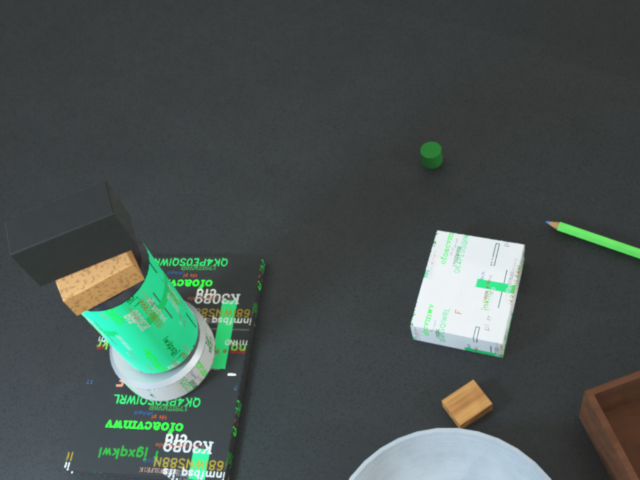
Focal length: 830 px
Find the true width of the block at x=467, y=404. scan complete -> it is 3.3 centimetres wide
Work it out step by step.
Real size = 3.3 cm (given)
So the width is 3.3 cm.
